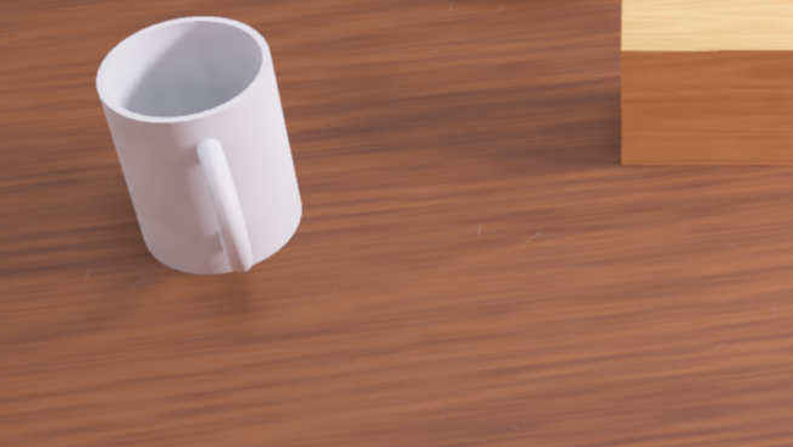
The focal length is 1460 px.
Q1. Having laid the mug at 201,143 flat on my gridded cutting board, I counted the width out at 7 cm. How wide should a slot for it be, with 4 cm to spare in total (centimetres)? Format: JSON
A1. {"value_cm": 11}

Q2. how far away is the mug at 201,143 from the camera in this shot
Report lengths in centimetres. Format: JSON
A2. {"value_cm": 59.9}

